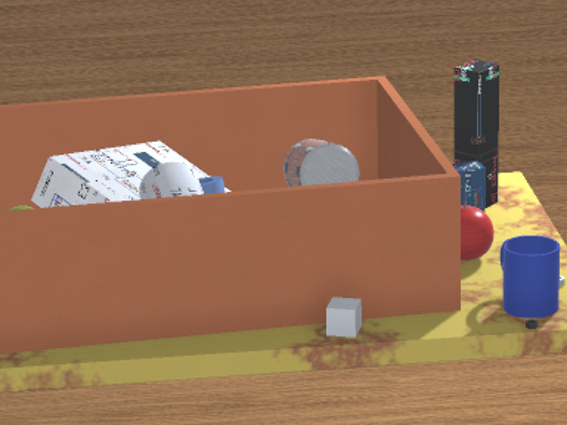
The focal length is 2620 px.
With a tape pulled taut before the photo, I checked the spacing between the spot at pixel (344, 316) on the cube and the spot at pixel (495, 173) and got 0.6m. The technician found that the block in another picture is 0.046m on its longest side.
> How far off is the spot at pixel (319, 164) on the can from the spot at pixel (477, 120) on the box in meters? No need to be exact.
roughly 0.4m
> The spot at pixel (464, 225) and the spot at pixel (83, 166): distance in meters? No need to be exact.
roughly 0.6m
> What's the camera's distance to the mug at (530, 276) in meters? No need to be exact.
roughly 3.8m
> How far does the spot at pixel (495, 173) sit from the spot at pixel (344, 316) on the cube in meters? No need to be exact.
0.6m
